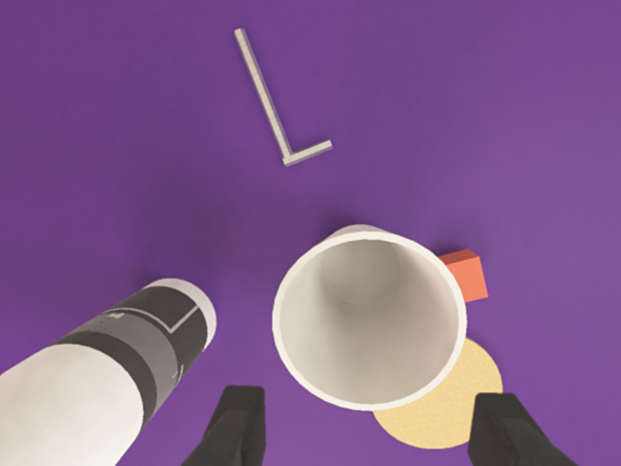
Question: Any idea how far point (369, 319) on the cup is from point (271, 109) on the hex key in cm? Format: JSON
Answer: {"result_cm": 14.4}

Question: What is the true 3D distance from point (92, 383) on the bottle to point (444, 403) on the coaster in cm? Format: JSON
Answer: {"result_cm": 21.6}

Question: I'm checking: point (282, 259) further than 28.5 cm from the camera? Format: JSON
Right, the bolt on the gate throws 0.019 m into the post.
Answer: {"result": false}

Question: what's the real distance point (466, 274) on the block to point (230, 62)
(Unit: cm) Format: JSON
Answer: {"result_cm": 19.5}

